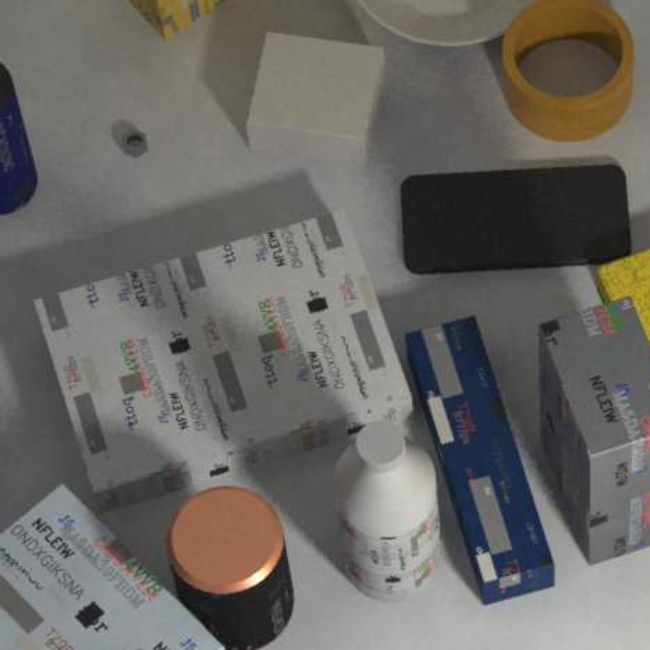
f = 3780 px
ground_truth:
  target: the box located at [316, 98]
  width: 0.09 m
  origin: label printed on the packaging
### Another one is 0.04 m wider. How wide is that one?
0.13 m.

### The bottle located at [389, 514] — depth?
2.46 m.

